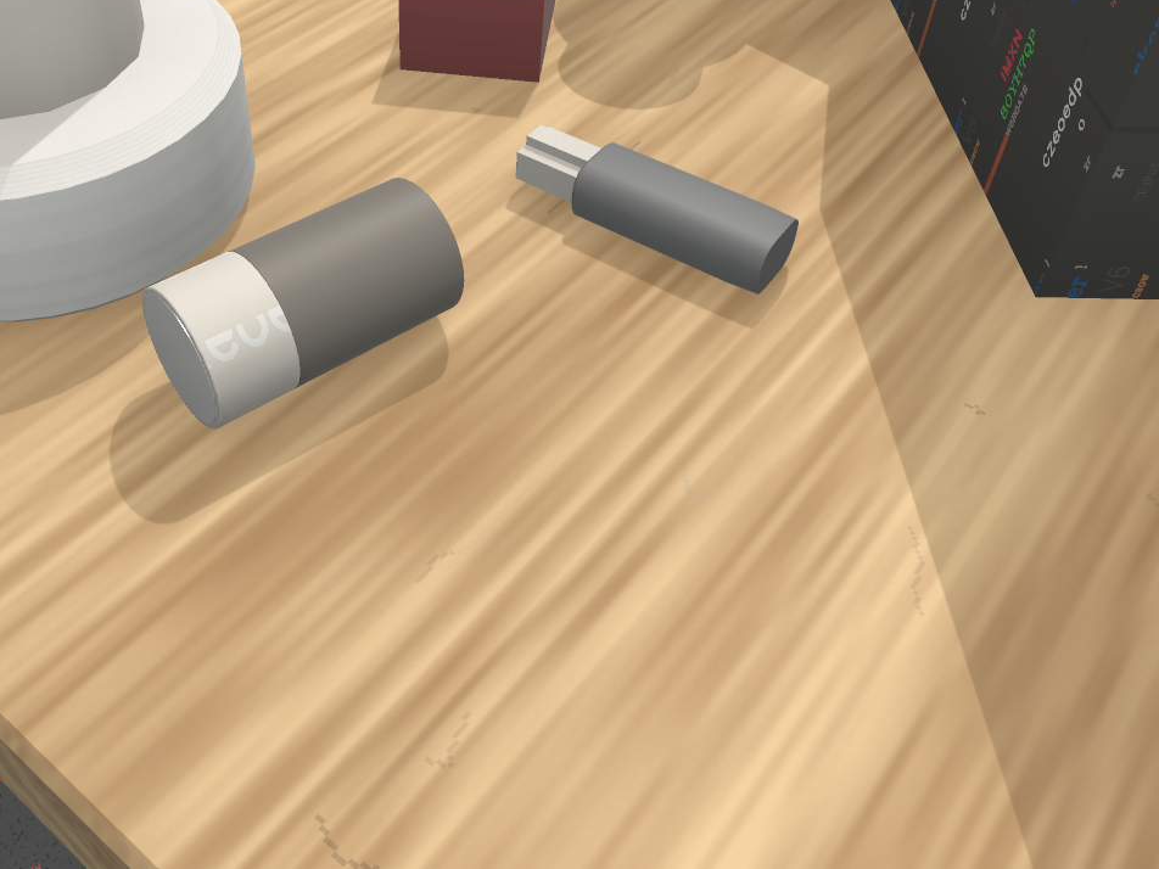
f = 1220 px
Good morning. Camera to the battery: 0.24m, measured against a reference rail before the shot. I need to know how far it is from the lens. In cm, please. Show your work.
Depth = 24.0 cm, as given
So the depth is 24.0 cm.
